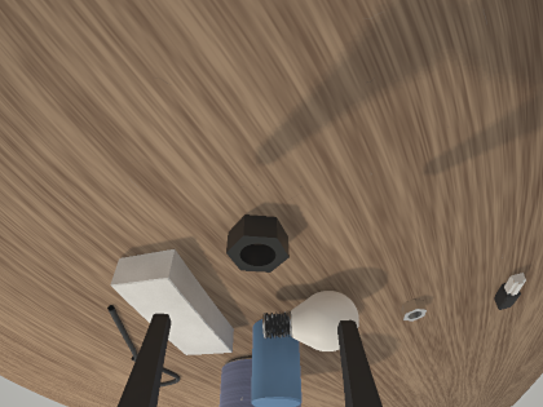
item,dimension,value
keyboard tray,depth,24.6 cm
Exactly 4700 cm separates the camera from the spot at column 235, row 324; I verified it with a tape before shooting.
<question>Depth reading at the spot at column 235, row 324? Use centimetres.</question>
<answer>4700 cm can't be right. It looks like about 22.7 cm.</answer>
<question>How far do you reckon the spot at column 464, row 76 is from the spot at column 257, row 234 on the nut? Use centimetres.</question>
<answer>10.8 cm</answer>
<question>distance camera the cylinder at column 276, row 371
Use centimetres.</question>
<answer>18.8 cm</answer>
